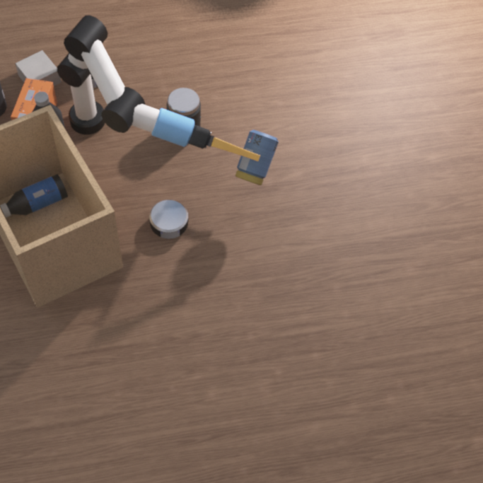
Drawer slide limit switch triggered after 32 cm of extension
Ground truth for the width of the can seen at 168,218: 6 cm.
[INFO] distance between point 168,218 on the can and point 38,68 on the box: 39 cm
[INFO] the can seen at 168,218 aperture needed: 6 cm
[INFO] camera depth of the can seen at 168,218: 125 cm
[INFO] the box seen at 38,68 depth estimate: 139 cm
